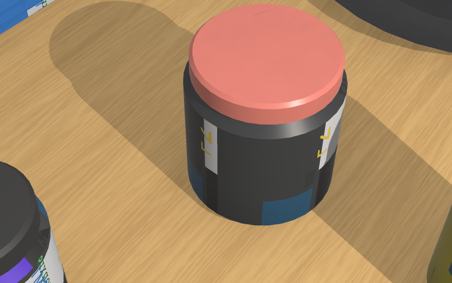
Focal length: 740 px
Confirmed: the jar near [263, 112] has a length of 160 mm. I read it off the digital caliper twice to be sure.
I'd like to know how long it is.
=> 160 mm, as you mentioned.
